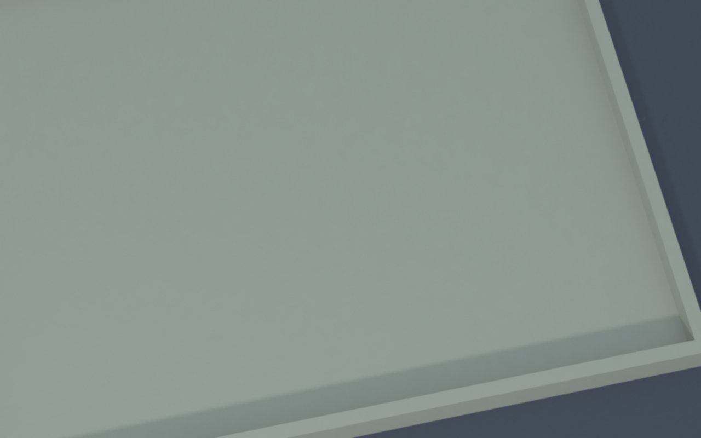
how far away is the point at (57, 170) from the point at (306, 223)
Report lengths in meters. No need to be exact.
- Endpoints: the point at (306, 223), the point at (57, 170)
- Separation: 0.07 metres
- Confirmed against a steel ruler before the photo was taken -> 0.07
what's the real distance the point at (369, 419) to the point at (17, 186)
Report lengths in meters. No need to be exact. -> 0.12
